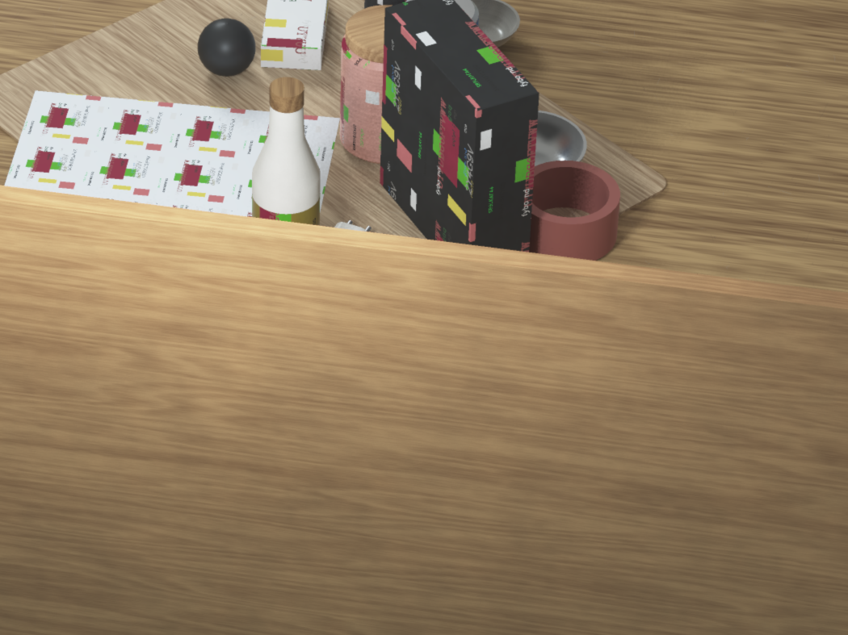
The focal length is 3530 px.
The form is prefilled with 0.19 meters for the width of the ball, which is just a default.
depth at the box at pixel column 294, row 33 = 3.46 meters
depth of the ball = 3.41 meters
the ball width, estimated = 0.06 meters
